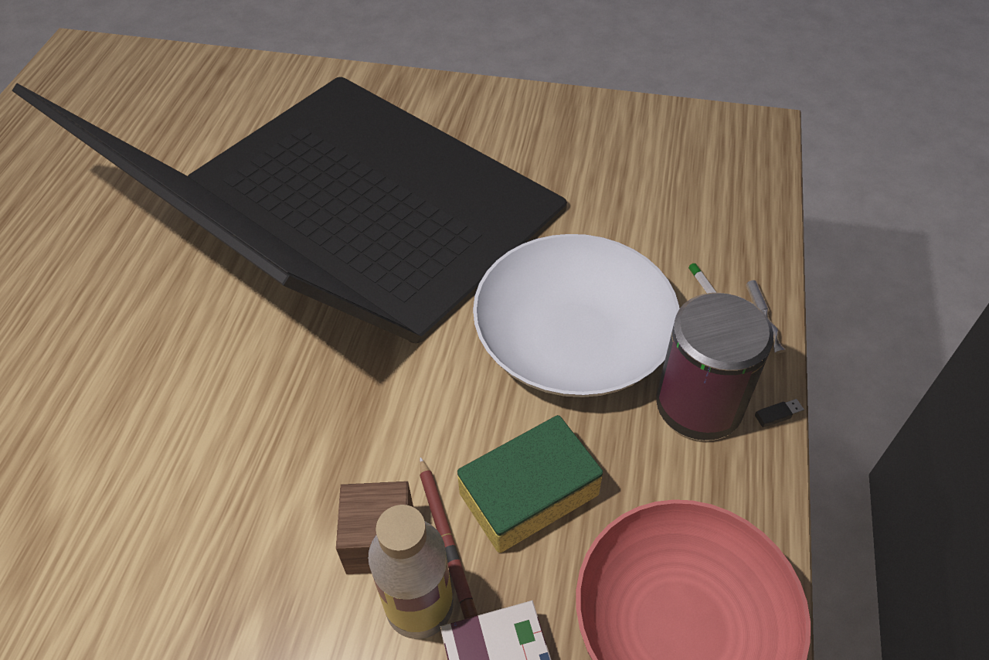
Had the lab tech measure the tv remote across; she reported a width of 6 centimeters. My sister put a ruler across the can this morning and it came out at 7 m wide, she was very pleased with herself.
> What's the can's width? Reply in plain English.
That 7 m doesn't fit this picture. I'd estimate 7 centimeters.
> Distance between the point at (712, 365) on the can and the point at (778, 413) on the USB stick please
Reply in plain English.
It's about 12.7 centimeters.
